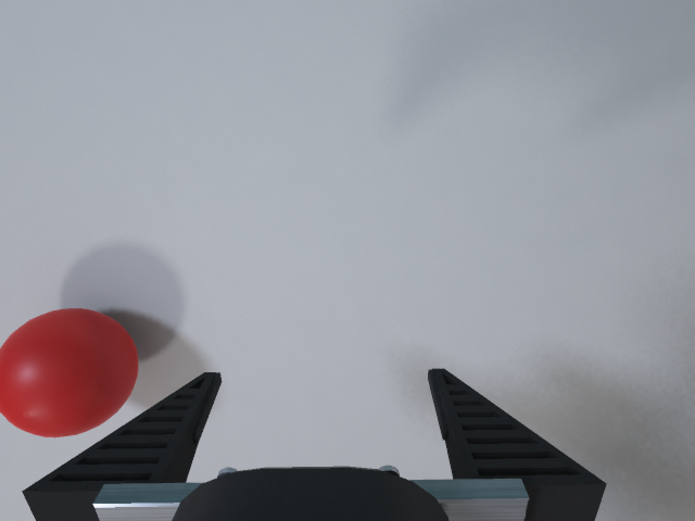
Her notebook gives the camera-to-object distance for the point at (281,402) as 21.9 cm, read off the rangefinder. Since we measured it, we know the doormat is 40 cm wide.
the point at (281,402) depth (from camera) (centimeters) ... 21.9
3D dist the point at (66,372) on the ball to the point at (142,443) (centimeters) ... 9.1
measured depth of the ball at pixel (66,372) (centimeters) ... 16.2
